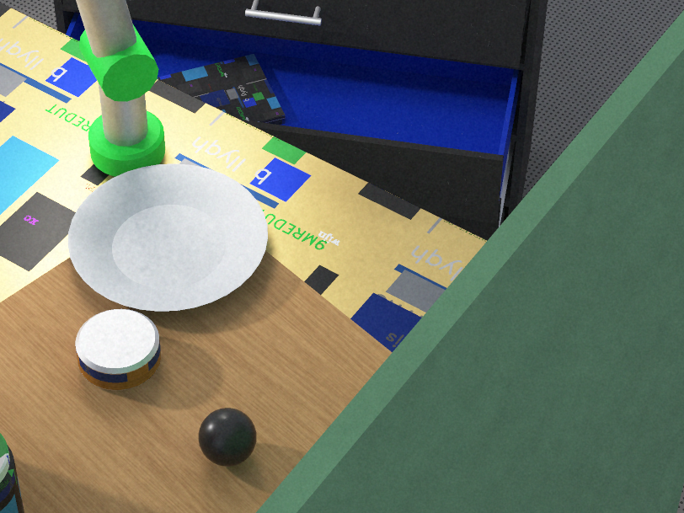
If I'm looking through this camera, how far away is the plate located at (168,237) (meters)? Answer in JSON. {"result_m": 2.11}
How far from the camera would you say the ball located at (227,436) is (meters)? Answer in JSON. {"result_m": 1.87}
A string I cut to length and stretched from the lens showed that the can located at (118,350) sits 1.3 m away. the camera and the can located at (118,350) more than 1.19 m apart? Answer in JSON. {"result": true}
